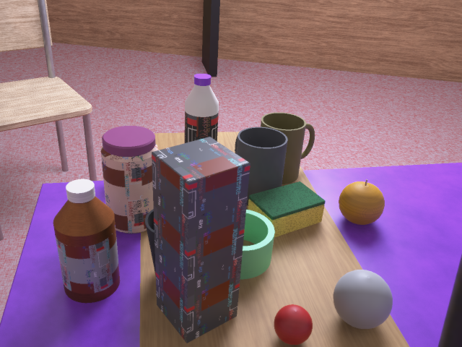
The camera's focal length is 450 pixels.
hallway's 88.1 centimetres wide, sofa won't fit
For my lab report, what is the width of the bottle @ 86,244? Approximately 6.4 centimetres.
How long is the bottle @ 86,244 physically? Approximately 15.1 centimetres.
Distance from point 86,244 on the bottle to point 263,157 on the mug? Approximately 30.3 centimetres.
